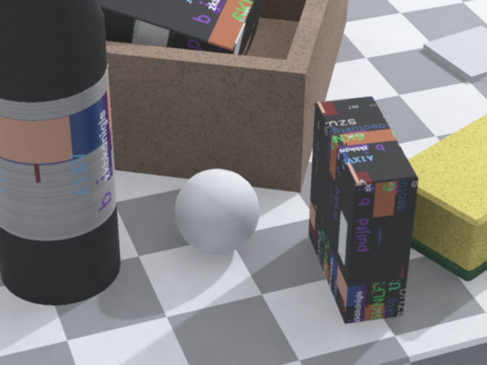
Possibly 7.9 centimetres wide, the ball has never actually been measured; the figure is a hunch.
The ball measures 4.1 centimetres across.
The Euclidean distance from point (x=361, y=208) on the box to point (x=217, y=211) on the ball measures 8.4 centimetres.
